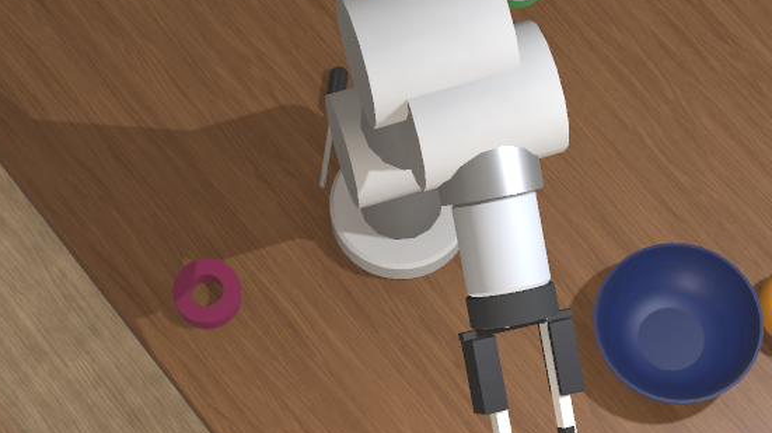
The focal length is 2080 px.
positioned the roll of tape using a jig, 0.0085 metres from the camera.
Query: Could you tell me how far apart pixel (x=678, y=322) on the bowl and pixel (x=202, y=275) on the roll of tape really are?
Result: Around 0.5 metres
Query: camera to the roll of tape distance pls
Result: Roughly 2 metres. The 0.0085 metres figure must have the wrong number or unit.
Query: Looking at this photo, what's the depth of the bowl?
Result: Around 2 metres
